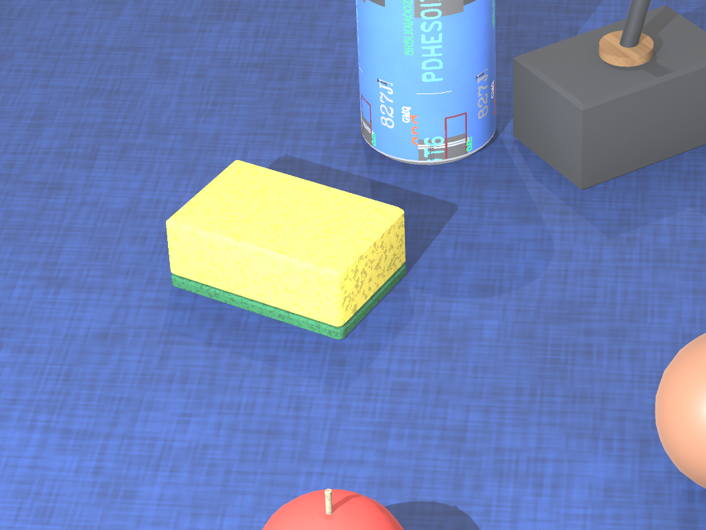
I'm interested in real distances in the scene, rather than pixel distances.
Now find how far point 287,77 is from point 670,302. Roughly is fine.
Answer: 27 centimetres.
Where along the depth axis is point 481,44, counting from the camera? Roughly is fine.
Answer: 116 centimetres.
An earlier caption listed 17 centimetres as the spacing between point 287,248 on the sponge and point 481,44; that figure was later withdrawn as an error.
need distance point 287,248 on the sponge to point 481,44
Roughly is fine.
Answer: 16 centimetres.
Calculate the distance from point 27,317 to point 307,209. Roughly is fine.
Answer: 13 centimetres.
